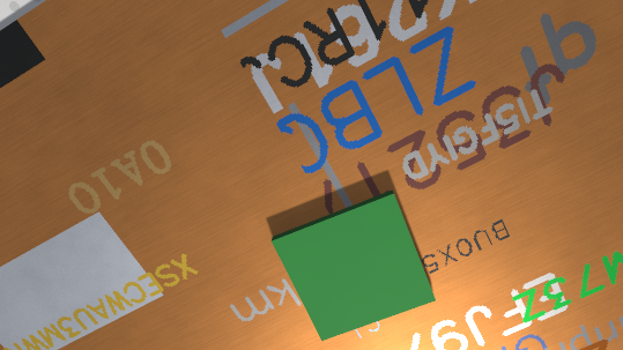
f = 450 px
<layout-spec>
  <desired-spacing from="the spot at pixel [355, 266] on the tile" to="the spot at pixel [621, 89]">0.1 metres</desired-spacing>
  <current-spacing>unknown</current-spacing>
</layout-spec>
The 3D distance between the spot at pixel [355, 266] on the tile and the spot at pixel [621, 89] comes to 0.138 metres.
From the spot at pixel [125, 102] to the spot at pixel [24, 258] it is 0.094 metres.
